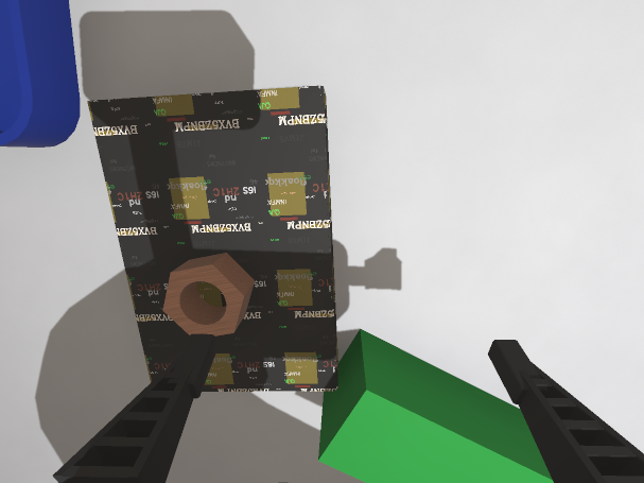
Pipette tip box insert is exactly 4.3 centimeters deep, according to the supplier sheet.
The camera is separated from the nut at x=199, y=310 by 17.7 centimeters.
